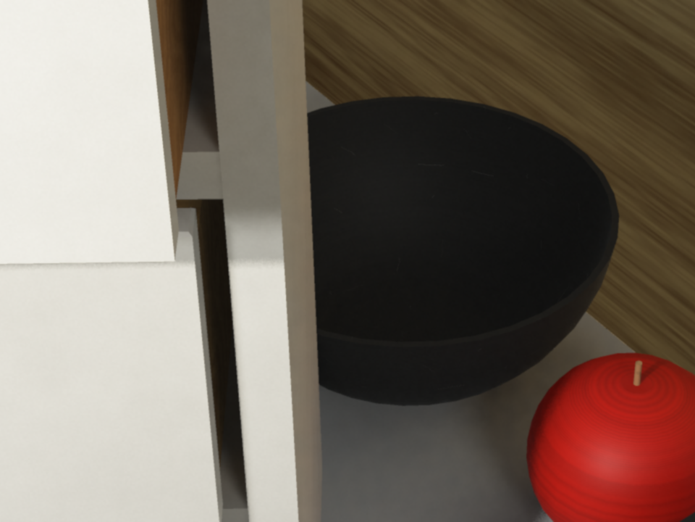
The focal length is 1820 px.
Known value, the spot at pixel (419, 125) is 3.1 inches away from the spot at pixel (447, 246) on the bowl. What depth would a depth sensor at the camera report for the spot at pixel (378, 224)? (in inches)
46 inches
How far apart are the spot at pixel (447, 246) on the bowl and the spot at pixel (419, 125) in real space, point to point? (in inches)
3.1 inches
